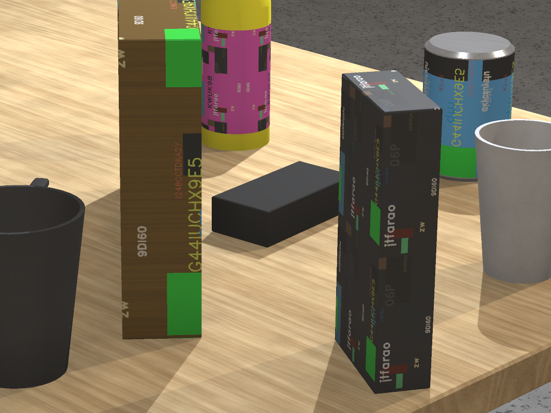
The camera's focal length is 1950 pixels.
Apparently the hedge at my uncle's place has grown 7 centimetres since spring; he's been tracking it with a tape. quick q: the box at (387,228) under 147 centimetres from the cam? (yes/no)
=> yes
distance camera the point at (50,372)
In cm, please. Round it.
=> Relative to the camera, the point at (50,372) sits at a depth of 123 centimetres.
